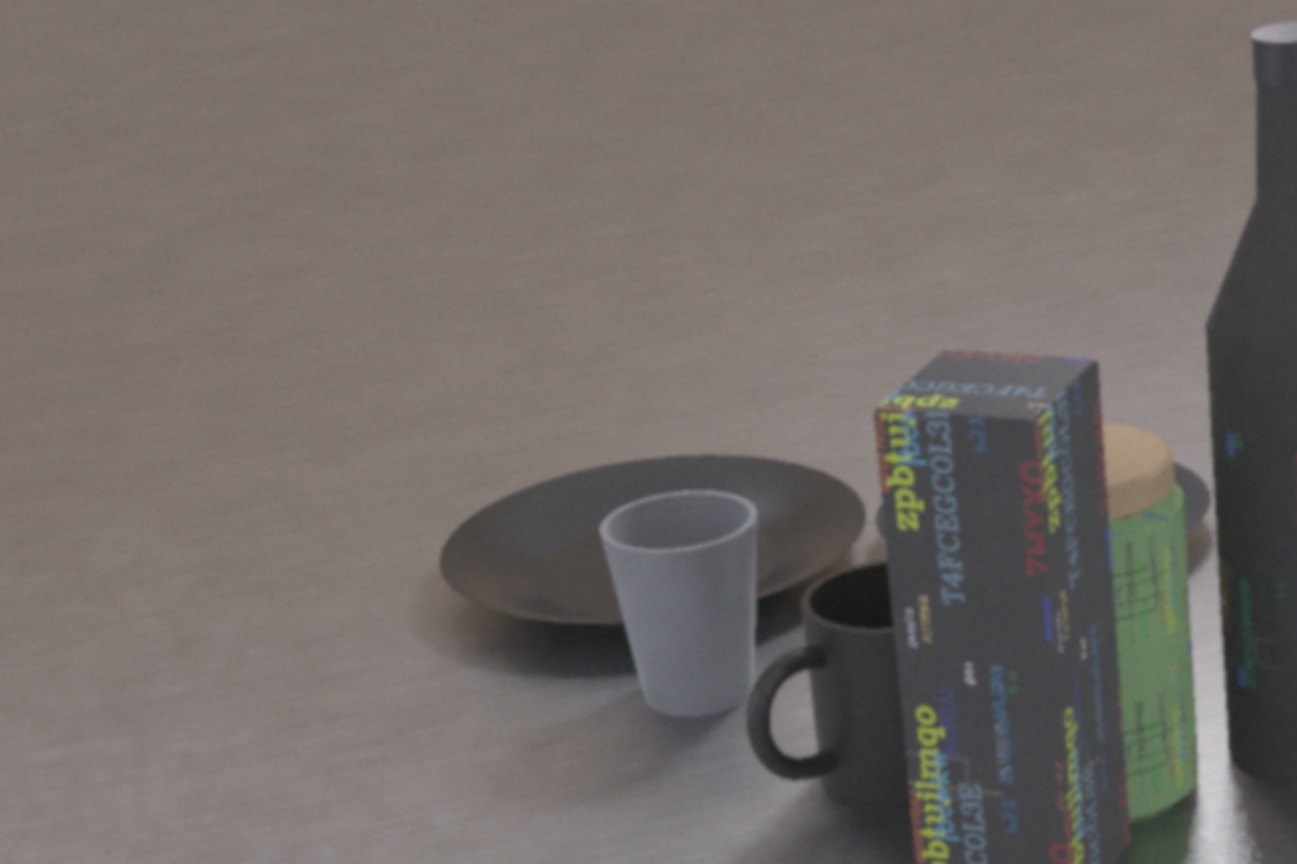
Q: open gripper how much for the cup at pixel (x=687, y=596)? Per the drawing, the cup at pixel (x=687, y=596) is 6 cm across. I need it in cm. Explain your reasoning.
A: Real size ≈ 6.0 cm, as given
There's nothing to calculate: the width is 6.0 cm.
